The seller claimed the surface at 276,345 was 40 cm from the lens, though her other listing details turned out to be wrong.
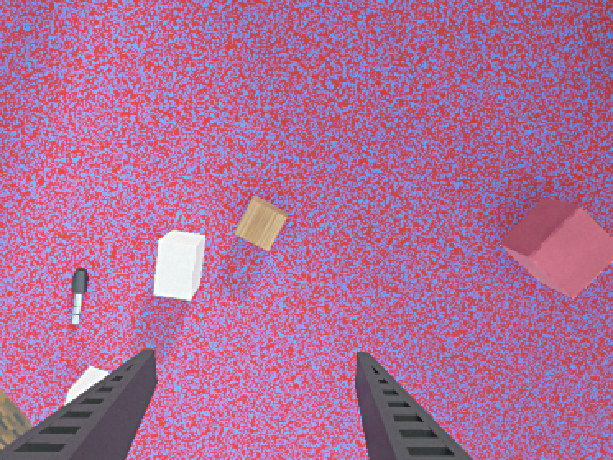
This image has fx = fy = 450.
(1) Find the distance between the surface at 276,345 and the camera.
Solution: about 41 cm
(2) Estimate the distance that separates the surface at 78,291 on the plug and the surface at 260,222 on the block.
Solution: about 17 cm
